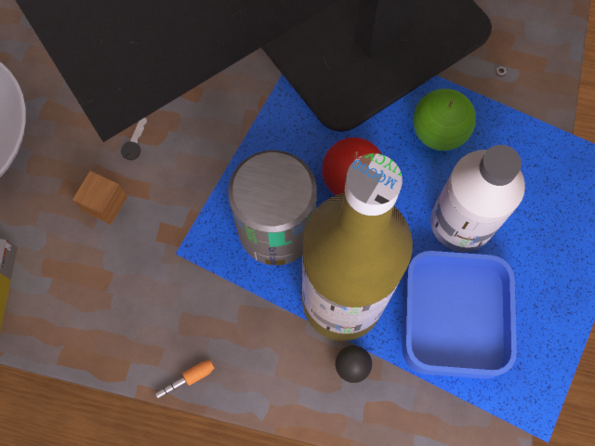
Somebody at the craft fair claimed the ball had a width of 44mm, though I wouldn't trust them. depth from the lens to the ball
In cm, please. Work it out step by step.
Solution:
Physical span ≈ 3.1 cm
Edges: (336, 364), (371, 364)
Span in the image = 371 − 336 = 35 px
Focal length ≈ 700 px
Depth = focal length × physical span ÷ span in the image = 700 × 3.1 ÷ 35 = 62.0 cm
